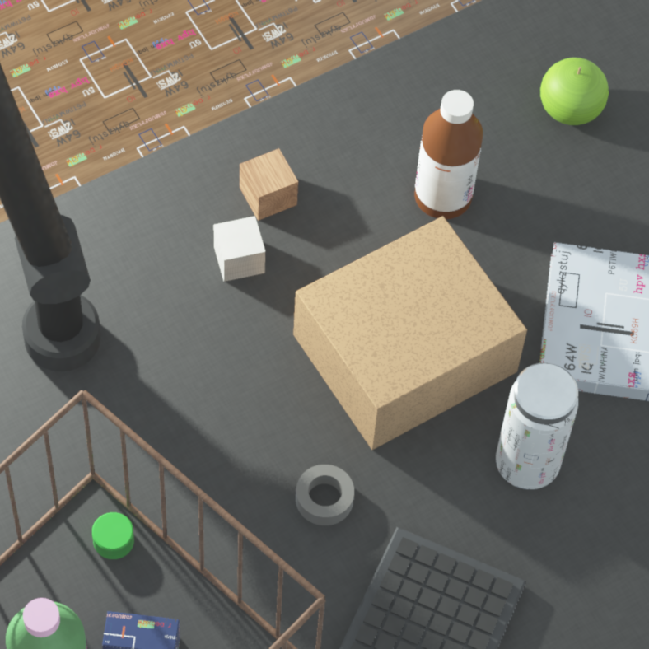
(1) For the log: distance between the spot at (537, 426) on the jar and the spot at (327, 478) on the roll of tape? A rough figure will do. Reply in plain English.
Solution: Around 0.2 metres, point to point.
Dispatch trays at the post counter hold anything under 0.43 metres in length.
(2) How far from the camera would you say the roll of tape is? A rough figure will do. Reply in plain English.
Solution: I'd say 2.2 metres.
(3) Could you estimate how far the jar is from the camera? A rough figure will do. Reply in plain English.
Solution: The depth is 2.1 metres.
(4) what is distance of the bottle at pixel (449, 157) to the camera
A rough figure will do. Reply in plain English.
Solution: About 2.2 metres from the camera.
